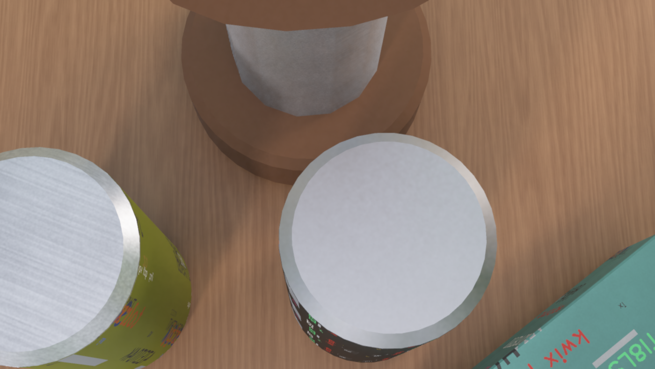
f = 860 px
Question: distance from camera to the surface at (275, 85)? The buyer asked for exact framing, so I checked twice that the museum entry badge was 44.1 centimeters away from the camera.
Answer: approximately 32.6 centimeters

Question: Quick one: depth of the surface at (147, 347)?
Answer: approximately 32 centimeters

